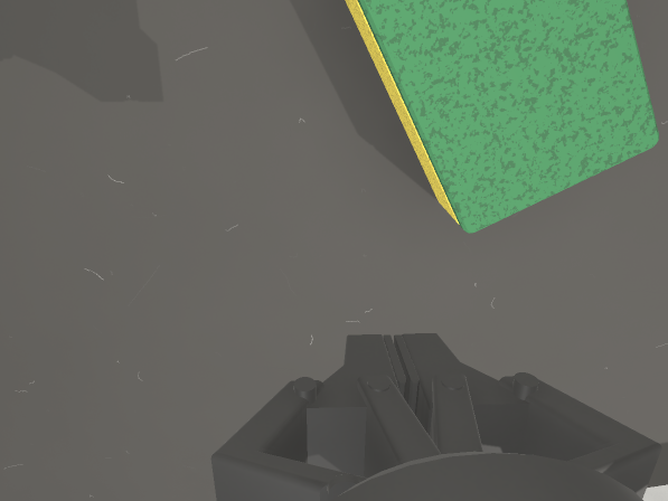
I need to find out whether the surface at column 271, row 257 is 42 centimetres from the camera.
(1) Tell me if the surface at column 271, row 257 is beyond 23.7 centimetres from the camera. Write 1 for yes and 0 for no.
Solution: 0
